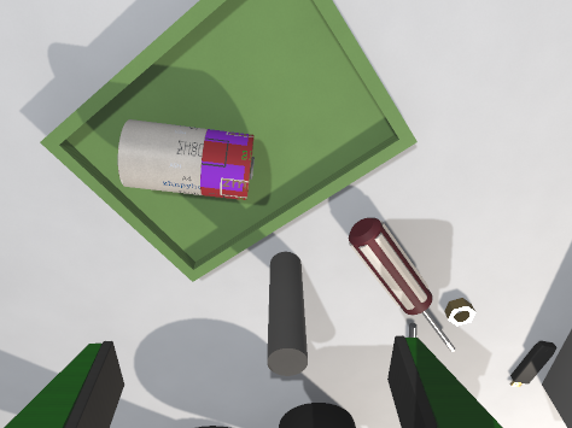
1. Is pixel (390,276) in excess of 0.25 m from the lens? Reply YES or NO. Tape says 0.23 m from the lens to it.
NO
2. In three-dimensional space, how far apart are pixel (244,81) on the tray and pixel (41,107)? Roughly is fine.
0.09 m
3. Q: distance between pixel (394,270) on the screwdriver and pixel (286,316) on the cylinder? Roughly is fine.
0.06 m
